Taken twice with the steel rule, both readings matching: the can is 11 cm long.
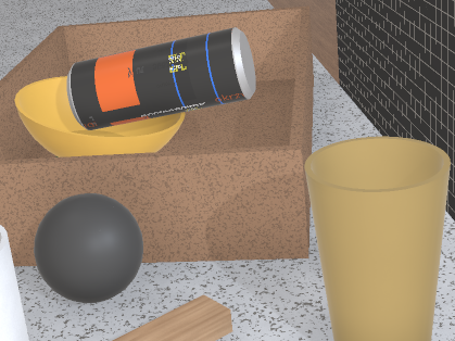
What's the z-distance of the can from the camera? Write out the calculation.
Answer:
Physical size = 11.0 cm (from the question)
Endpoints: (69, 97), (252, 61)
Size in the image = √((252 − 69)² + (97 − 61)²) = 187 px
Focal length ≈ 890 px
Distance = focal length × physical size / size in the image = 890 × 11.0 / 187 = 52.4 cm
